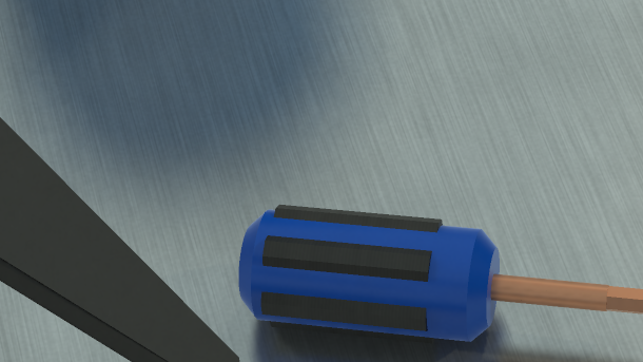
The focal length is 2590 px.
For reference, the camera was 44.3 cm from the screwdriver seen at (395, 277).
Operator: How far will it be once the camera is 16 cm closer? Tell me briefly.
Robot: It works out to 28.3 cm.
